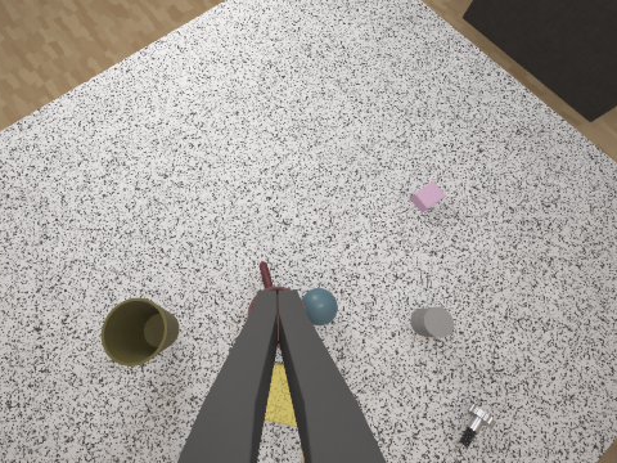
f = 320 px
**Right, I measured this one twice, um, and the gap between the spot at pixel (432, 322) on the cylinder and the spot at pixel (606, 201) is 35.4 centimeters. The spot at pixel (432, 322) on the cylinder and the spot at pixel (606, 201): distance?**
35.4 centimeters.

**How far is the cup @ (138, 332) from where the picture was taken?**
Approximately 38.3 centimeters.

